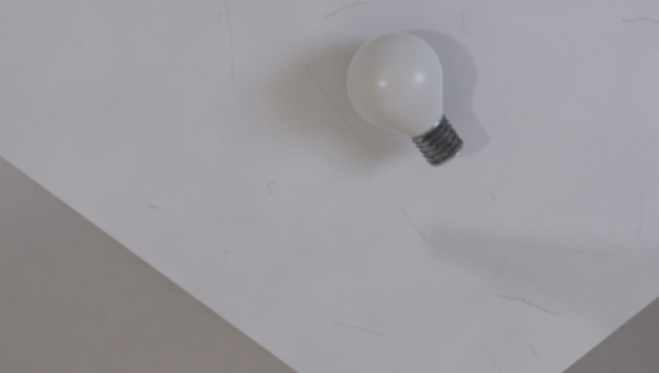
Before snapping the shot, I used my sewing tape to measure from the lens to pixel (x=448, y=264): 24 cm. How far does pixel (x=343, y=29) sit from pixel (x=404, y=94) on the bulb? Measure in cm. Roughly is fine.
3 cm

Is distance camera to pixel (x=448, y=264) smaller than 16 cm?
no

